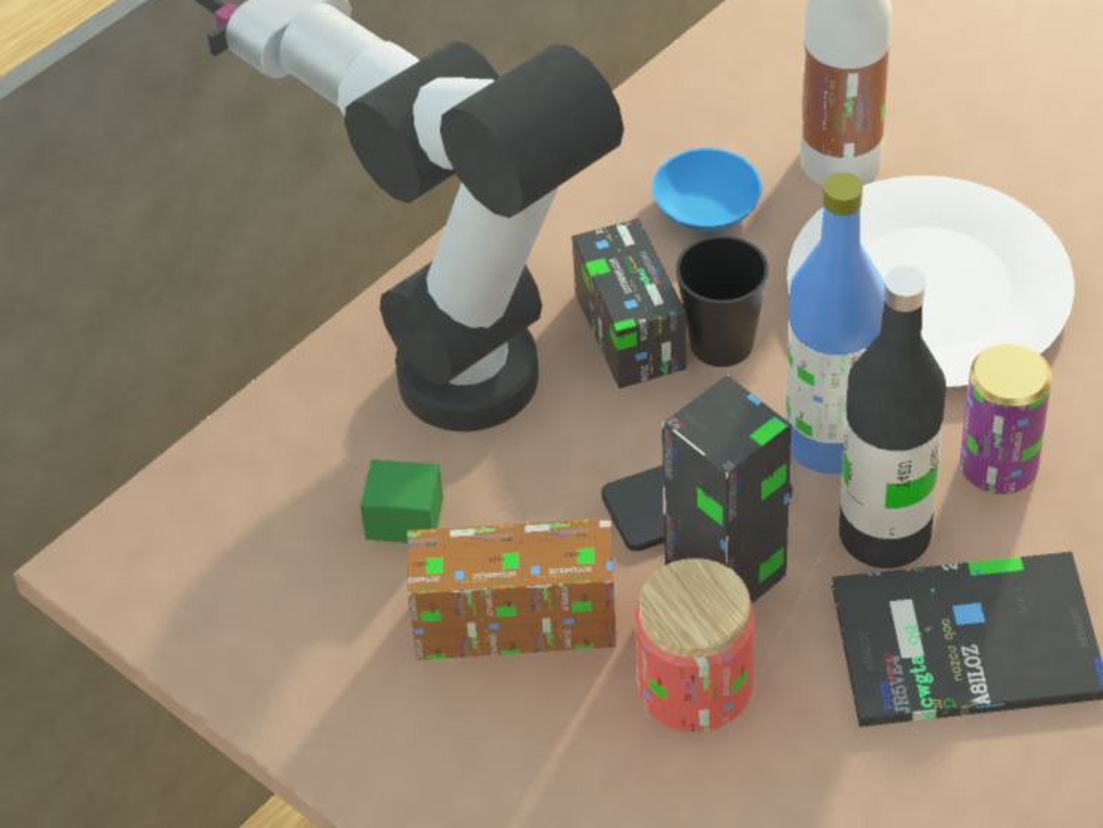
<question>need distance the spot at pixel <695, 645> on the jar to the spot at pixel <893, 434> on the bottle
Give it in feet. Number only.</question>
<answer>0.7</answer>
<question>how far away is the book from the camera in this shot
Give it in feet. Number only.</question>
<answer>6.7</answer>
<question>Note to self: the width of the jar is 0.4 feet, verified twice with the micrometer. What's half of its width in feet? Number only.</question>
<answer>0.2</answer>
